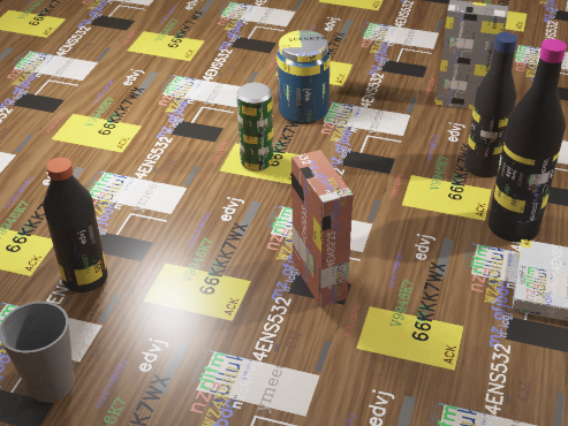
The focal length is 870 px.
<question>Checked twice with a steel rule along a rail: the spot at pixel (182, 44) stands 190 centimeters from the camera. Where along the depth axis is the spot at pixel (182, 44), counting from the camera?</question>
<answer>190 centimeters</answer>
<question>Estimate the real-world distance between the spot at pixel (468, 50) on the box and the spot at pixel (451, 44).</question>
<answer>3.4 centimeters</answer>
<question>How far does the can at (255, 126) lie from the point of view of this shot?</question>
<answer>149.4 centimeters</answer>
